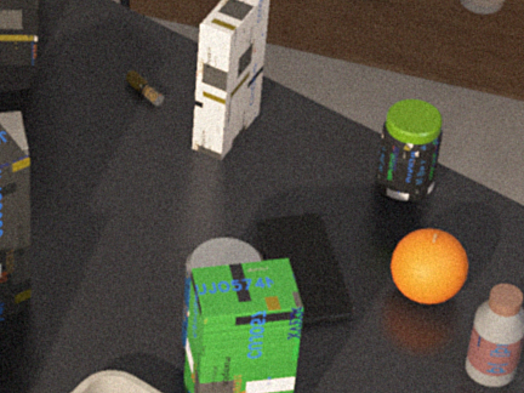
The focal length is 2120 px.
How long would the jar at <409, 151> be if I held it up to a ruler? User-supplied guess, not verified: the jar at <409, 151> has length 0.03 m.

I'd put the jar at <409, 151> at 0.1 m.

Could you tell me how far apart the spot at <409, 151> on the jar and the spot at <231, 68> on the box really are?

Somewhere around 0.2 m.

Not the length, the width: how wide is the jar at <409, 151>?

Just about 0.06 m.

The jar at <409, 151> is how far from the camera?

2.14 m from the camera.

